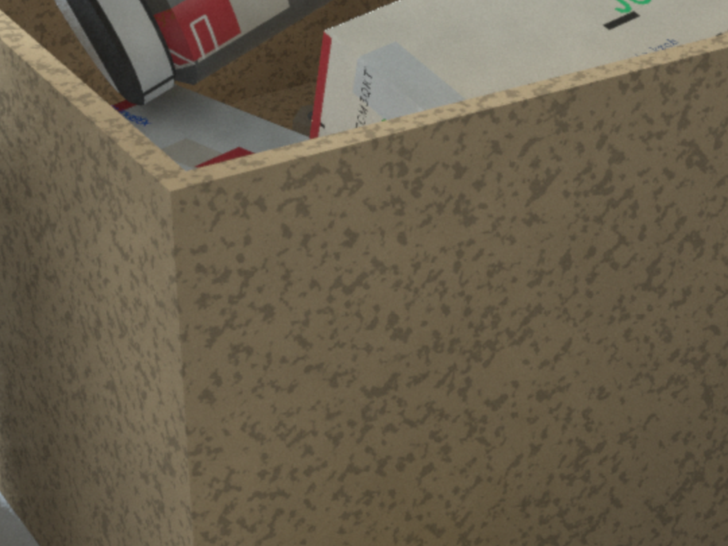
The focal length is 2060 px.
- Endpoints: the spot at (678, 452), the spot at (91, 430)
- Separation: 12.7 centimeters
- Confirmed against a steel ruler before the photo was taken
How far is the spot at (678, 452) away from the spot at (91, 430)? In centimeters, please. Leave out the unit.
12.7
